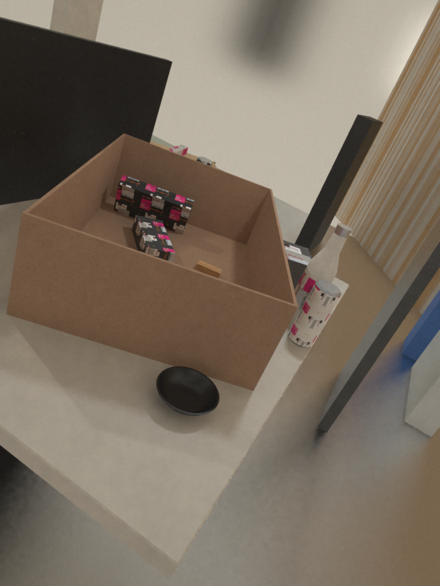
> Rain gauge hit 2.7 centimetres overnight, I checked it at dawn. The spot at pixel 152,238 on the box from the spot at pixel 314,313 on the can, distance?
approx 38 centimetres
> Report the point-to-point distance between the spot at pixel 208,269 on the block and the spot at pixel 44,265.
My estimate is 43.4 centimetres.
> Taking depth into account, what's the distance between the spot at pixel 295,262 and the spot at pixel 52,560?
It comes to 108.7 centimetres.
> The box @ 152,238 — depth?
97.1 centimetres or so.
